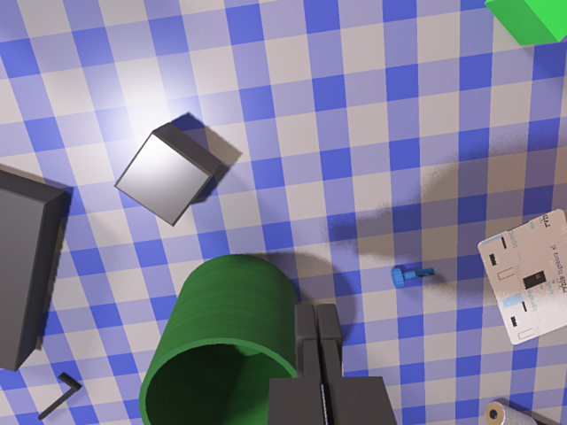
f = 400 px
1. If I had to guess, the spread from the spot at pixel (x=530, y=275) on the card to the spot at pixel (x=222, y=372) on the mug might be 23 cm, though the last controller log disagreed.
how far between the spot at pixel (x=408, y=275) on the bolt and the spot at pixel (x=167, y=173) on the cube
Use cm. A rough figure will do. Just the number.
16
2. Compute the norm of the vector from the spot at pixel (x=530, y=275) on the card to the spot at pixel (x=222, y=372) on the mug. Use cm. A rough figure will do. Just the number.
21
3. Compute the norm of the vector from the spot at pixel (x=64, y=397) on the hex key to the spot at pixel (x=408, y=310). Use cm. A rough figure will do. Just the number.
24
